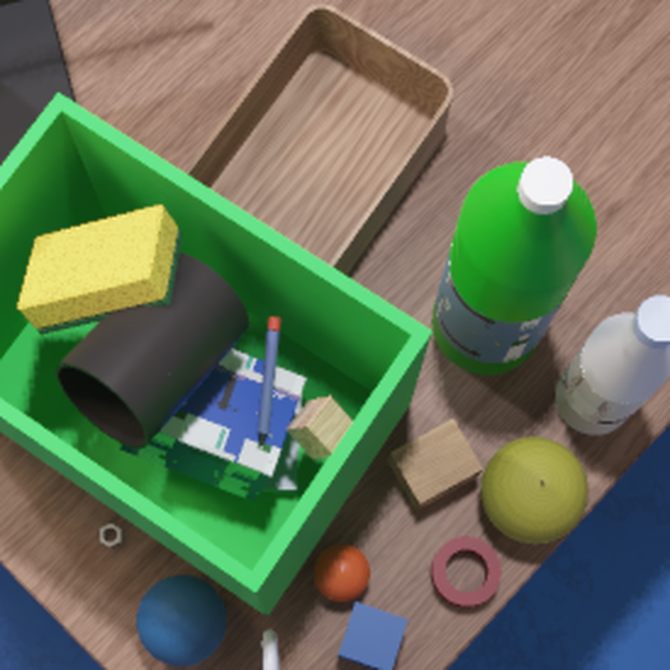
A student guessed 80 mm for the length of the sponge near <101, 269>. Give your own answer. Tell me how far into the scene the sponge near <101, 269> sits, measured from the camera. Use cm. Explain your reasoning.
Real span ~ 10.9 cm
Edge pixels: (23, 288), (180, 251)
Span in the image = sqrt((180 - 23)**2 + (288 - 251)**2) = 161 px
Focal length ~ 1430 px
Distance = focal length * real span / span in the image = 1430 * 10.9 / 161 = 96.8 cm
